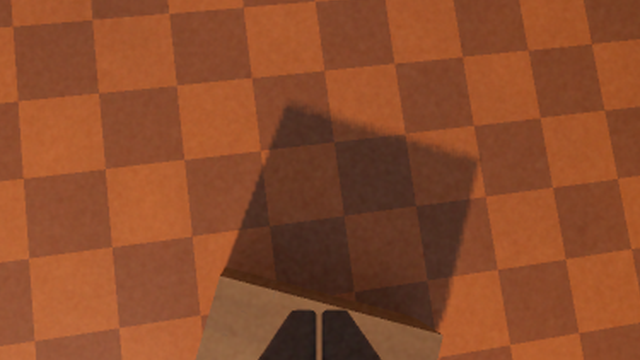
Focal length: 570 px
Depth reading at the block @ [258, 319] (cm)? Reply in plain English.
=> Roughly 16.3 cm from the viewpoint.
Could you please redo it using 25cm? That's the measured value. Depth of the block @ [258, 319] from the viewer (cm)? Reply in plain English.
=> It's 25 cm.
